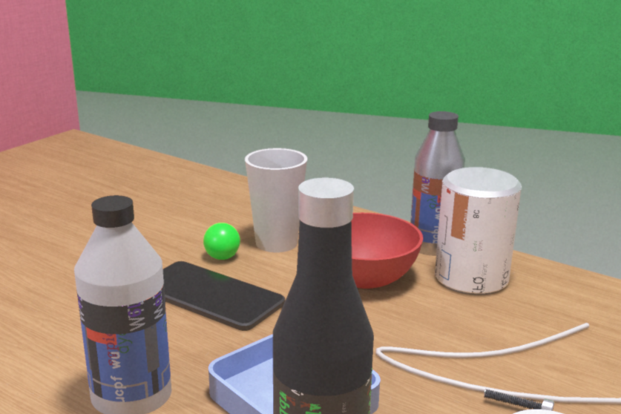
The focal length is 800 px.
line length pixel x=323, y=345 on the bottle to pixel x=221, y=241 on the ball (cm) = 41
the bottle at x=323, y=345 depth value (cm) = 45
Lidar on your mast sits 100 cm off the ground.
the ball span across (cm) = 4
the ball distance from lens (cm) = 85
